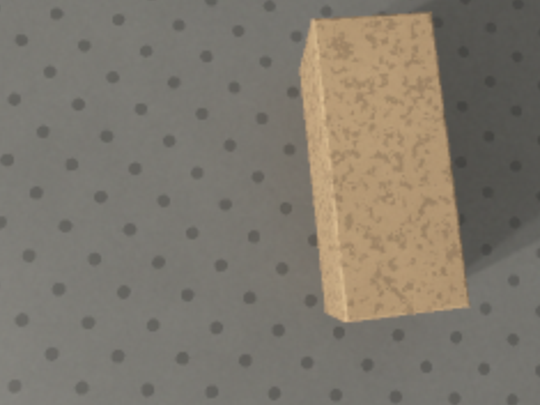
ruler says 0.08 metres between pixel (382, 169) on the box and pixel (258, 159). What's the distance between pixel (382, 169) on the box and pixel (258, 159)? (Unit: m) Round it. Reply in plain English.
0.08 metres, as you mentioned.

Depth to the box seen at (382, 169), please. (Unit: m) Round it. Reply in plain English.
0.25 metres from the camera.

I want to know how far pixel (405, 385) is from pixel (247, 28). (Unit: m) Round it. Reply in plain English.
0.17 metres

